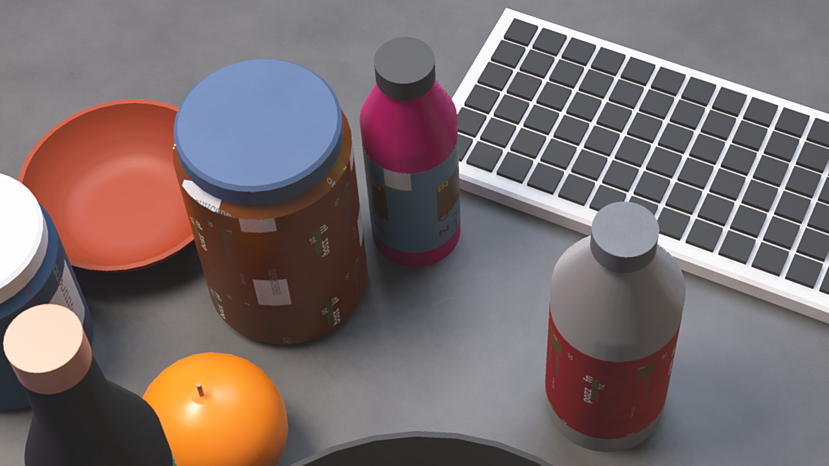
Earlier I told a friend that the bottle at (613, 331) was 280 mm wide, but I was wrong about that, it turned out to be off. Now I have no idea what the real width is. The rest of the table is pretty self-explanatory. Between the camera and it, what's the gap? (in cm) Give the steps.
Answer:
Real size ≈ 6.1 cm
Endpoints: (549, 319), (678, 333)
Size in pixels = √((678 - 549)² + (333 - 319)²) = 130 px
Focal length ≈ 1580 px
Distance = focal length · real size / size in pixels = 1580 · 6.1 / 130 = 74.1 cm
